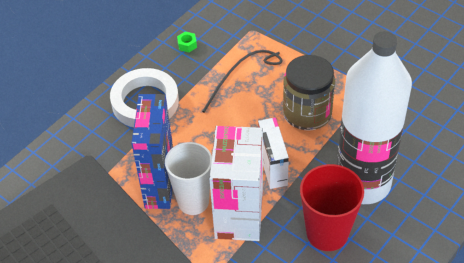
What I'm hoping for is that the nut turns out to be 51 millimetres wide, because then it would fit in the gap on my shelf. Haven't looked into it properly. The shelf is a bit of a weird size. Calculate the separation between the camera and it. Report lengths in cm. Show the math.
Actual span ≈ 3.2 cm
Endpoints: (178, 43), (195, 41)
Span in the image = √((195 - 178)² + (43 - 41)²) = 17 px
Focal length ≈ 840 px
Depth = focal length × actual span / span in the image = 840 × 3.2 / 17 = 158.1 cm
